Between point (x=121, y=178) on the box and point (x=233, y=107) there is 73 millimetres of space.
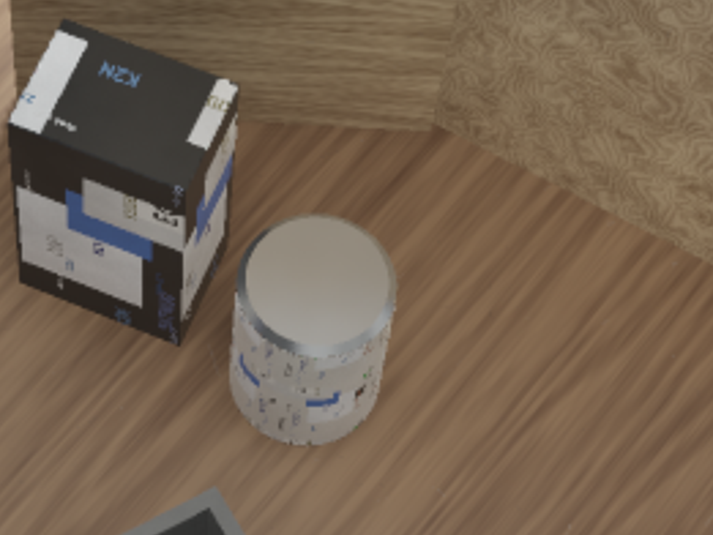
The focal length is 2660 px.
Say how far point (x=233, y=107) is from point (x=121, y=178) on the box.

The stated value is 73 millimetres.

